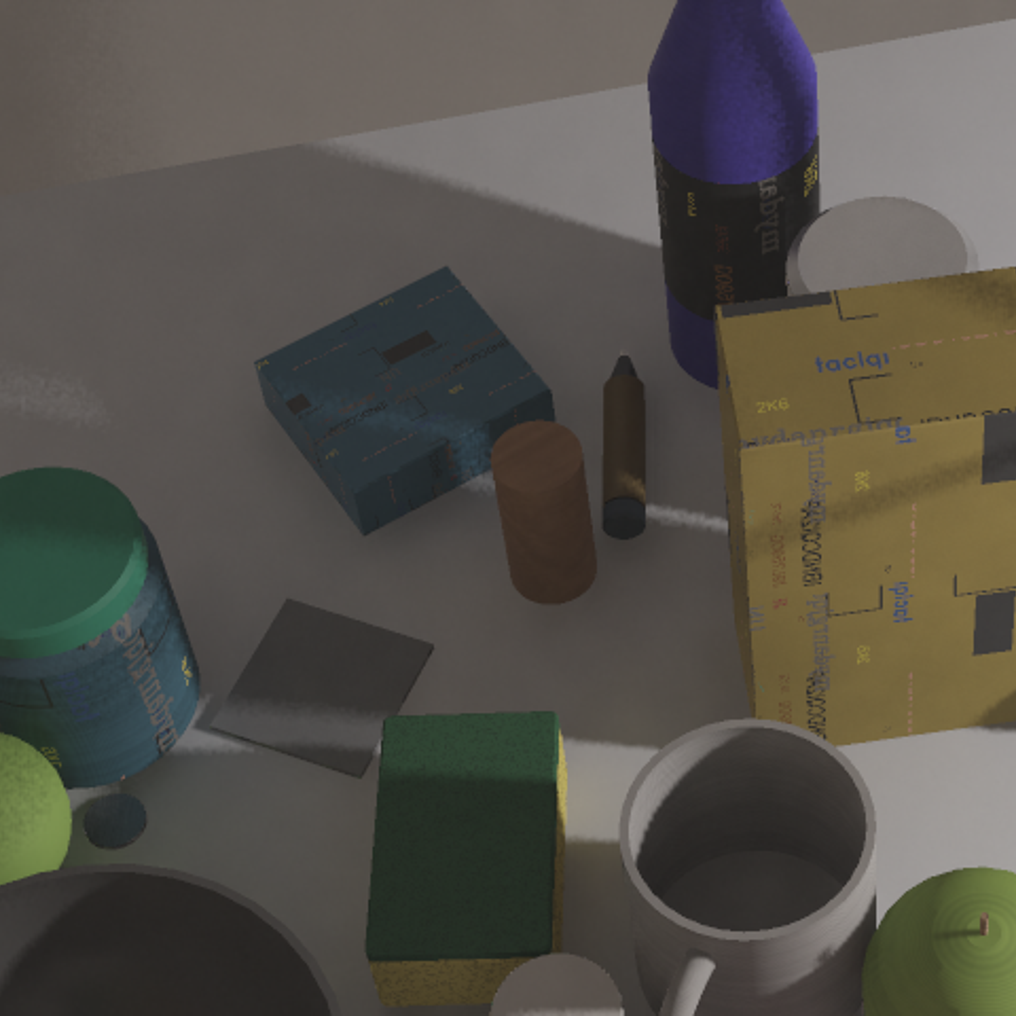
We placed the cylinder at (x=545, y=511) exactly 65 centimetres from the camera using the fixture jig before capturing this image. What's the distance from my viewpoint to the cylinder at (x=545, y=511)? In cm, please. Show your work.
Depth = 65.0 cm (your figure)
Answer: 65.0 cm
